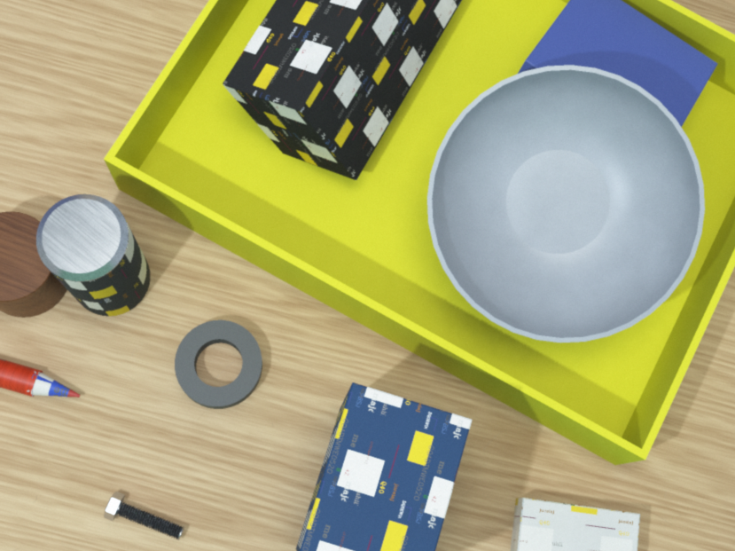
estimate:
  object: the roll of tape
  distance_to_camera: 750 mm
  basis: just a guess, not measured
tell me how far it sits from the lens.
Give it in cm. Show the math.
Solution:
Physical size ≈ 5.8 cm
Endpoints: (175, 364), (261, 364)
Size in pixels = 261 - 175 = 86 px
Focal length ≈ 1220 px
Depth = focal length × physical size / size in pixels = 1220 × 5.8 / 86 = 82.3 cm
